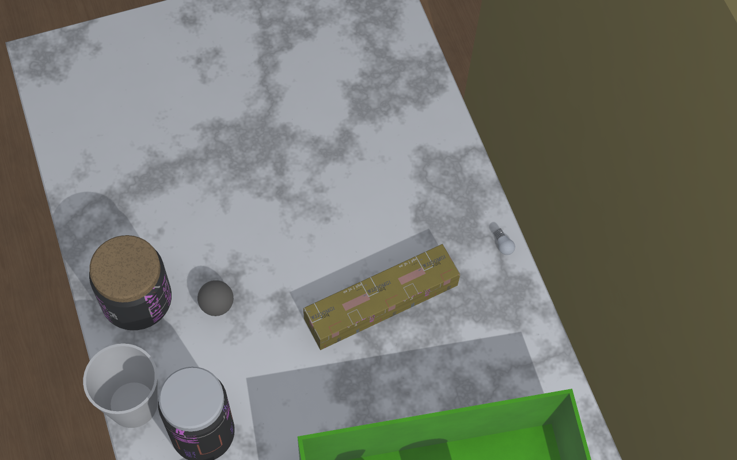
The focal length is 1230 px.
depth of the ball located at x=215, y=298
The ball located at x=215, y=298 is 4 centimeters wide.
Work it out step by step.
Real size ≈ 4.0 cm, as given
Endpoints: (202, 285), (228, 310)
Size in pixels = √((228 − 202)² + (310 − 285)²) = 36 px
Depth = focal length × real size / size in pixels = 1230 × 4.0 / 36 = 136.7 cm
